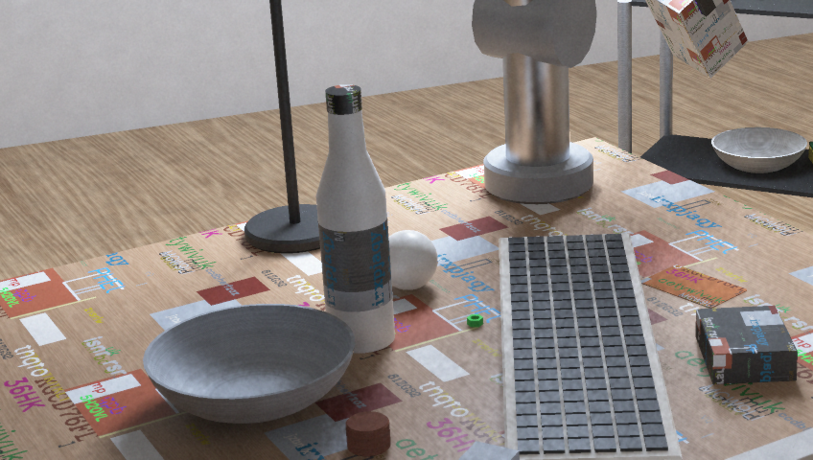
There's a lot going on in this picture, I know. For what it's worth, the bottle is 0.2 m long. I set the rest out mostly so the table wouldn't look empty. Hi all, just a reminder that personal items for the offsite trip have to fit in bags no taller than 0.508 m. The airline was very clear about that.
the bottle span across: 0.049 m
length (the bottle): 0.2 m
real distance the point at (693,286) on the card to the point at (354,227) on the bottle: 0.29 m
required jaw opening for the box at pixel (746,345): 0.065 m
